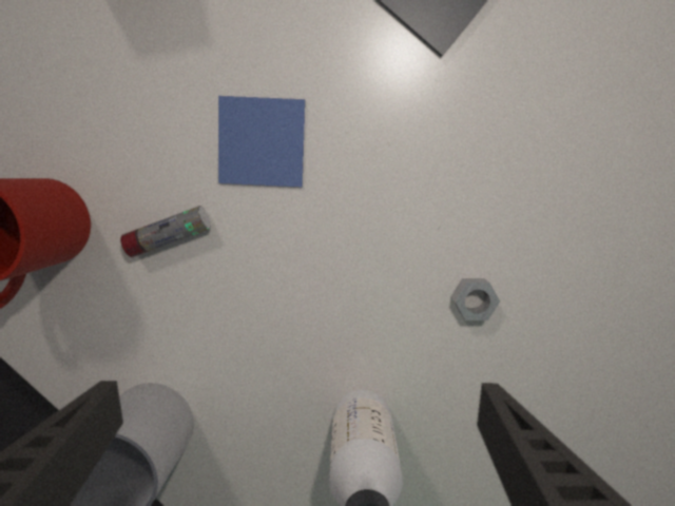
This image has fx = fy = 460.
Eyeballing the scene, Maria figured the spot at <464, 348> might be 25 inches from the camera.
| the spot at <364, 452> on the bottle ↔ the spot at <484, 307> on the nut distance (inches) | 6 |
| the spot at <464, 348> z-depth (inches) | 16 |
